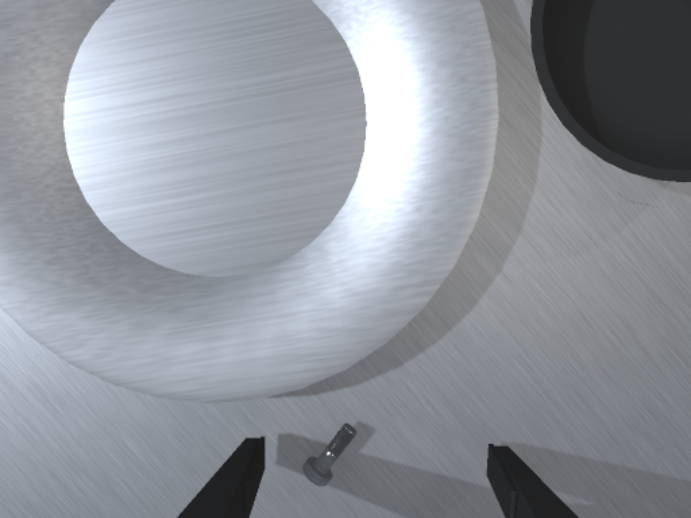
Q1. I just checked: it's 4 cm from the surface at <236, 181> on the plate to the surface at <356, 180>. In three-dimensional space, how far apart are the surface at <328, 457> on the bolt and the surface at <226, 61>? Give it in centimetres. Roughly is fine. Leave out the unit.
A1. 14

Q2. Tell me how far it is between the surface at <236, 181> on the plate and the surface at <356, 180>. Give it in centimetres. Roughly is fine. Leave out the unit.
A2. 4

